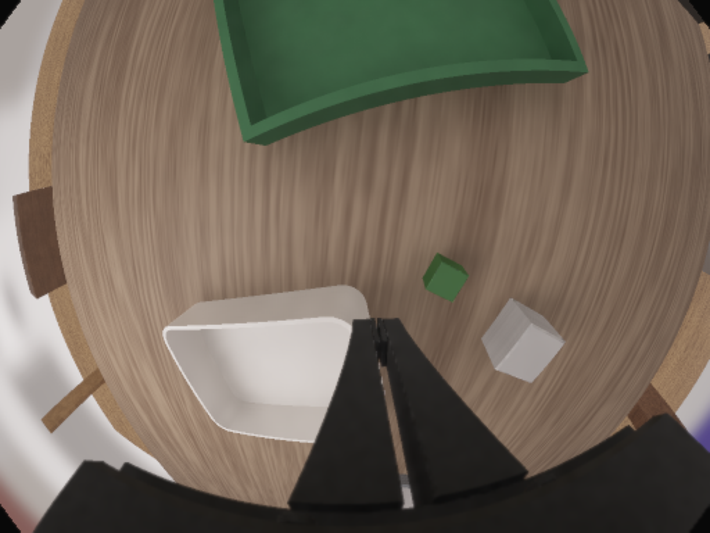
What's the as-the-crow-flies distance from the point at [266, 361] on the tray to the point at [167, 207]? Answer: approximately 6.8 inches
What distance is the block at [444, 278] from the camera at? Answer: approximately 6.4 inches
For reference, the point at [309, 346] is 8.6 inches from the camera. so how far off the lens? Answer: 8.6 inches
